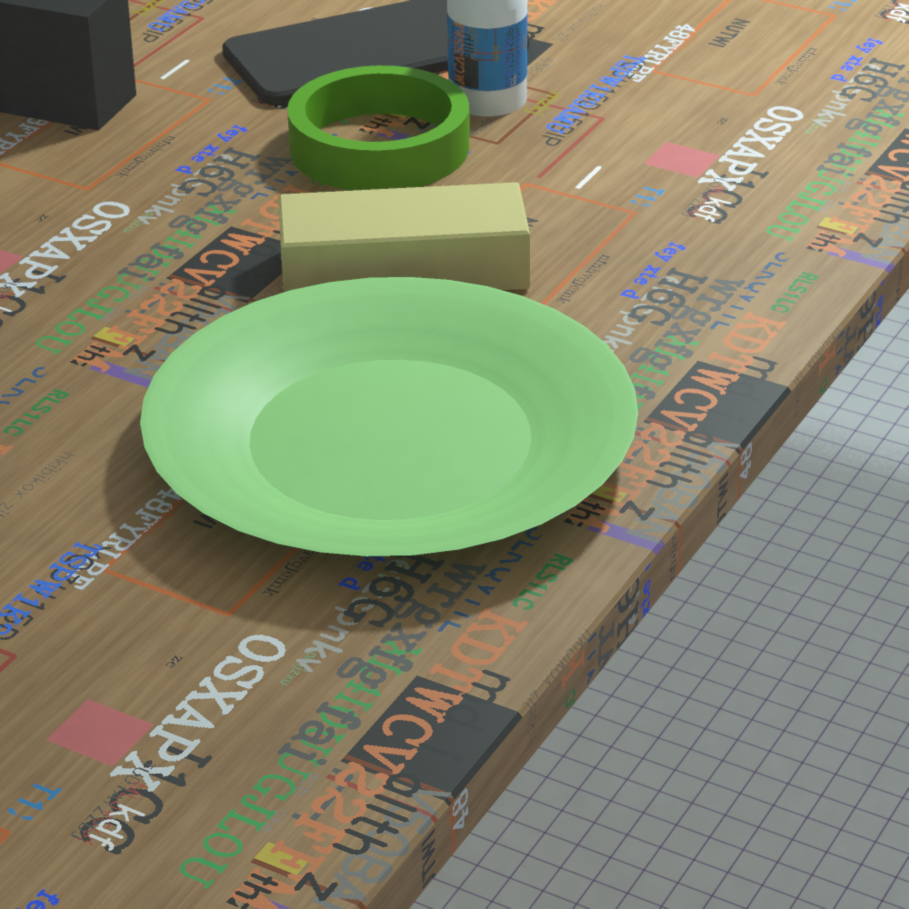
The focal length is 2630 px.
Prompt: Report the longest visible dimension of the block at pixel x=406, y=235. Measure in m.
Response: 0.117 metres.

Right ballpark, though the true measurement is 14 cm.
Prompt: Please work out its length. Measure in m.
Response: 0.14 metres.

